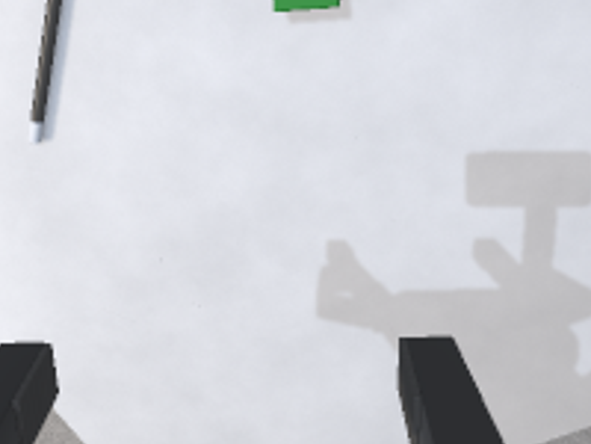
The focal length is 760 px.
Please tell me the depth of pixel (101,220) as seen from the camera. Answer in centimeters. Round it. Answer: Approx. 48 cm
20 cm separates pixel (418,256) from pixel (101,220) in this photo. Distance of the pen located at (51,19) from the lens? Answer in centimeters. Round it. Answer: Approx. 41 cm
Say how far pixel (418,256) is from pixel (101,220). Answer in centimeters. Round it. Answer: 20 cm
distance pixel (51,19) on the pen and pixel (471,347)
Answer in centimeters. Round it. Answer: Approx. 33 cm
